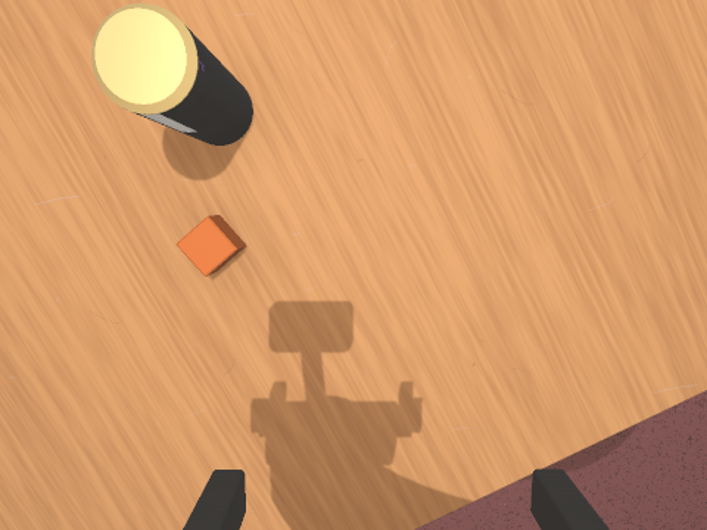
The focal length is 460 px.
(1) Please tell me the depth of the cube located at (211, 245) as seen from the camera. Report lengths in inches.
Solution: Depth: 13.4 in.
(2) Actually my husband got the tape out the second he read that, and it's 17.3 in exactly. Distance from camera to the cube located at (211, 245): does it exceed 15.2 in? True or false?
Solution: true
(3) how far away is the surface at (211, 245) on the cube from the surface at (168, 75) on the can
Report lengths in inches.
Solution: It comes to 7 in.
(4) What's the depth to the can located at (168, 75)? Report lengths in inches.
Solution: The depth is 11.5 in.
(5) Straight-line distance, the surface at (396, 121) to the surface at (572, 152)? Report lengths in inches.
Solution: I get 7.2 in.
